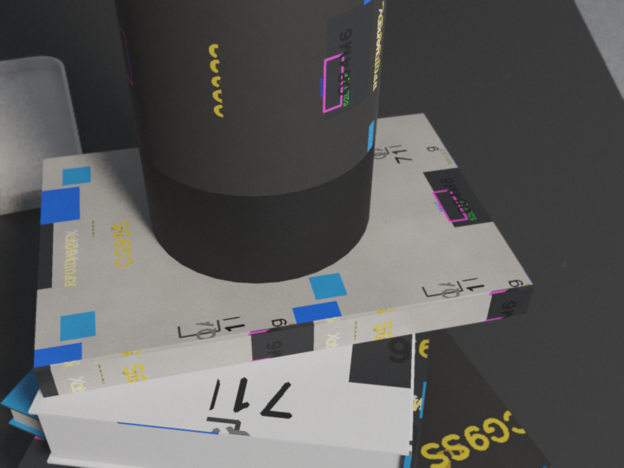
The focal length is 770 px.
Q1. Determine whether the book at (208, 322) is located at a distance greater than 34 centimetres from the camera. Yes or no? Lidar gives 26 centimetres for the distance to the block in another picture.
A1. No

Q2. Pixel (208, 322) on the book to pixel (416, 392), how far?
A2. 9.9 centimetres

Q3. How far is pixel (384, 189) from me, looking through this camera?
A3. 32.2 centimetres

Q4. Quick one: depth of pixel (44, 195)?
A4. 31.6 centimetres

